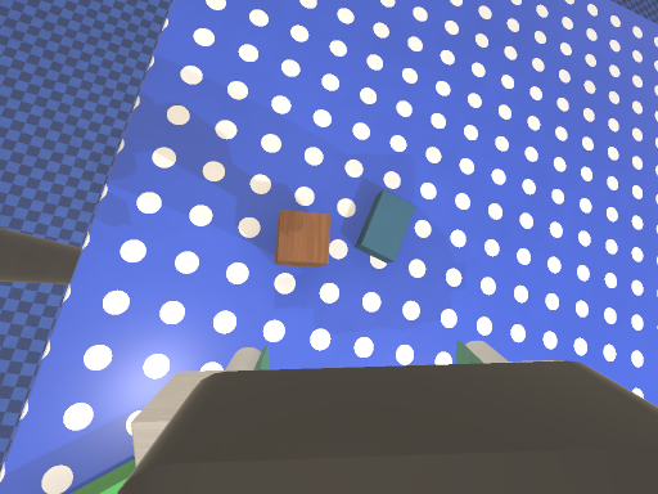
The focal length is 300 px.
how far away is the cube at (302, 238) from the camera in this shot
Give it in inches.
8

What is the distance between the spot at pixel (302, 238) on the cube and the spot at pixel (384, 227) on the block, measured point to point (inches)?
2.8

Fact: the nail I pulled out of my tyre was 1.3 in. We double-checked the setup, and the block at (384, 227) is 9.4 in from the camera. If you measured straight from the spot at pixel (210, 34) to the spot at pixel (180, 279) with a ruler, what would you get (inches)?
7.8

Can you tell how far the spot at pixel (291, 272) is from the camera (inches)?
9.2

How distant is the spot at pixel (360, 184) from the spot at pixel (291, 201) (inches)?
2.4

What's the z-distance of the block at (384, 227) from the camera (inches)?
9.4

